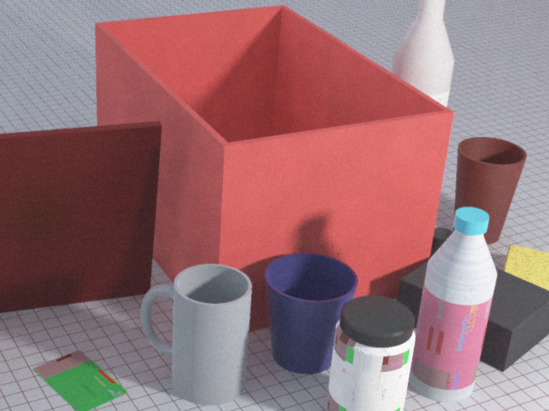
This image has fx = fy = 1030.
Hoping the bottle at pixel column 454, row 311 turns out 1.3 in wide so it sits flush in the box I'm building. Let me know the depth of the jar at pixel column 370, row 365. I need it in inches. 35.4
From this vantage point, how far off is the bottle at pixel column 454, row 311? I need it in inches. 37.2
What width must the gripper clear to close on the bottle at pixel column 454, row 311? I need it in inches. 2.5
